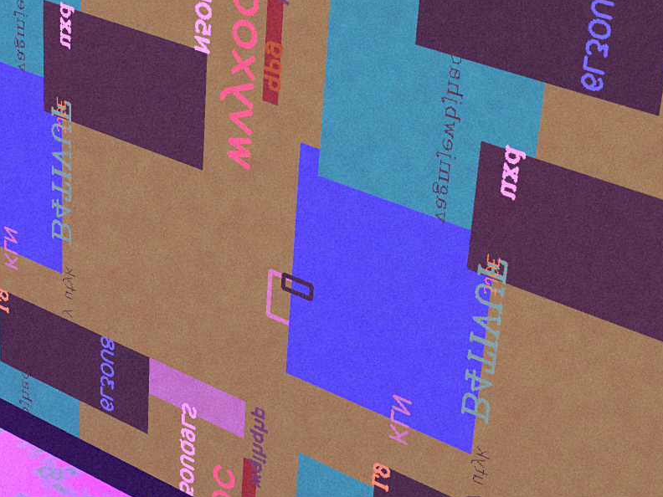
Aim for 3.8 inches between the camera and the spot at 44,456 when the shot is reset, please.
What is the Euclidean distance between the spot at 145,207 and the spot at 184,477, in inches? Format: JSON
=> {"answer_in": 3.1}
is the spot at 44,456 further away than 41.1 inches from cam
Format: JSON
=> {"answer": false}
